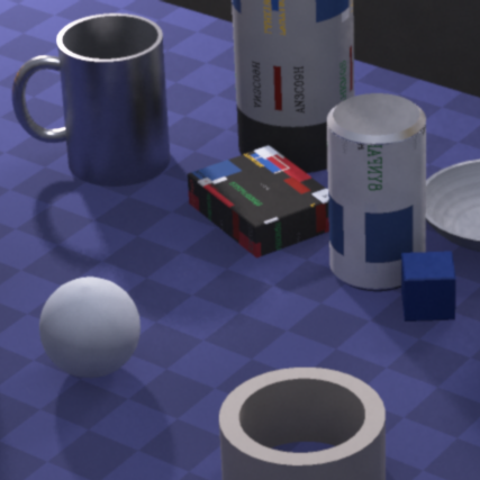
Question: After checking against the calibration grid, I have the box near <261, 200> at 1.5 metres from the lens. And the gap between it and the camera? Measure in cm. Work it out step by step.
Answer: Distance from the camera ≈ 150.0 cm (your figure)
Answer: 150.0 cm
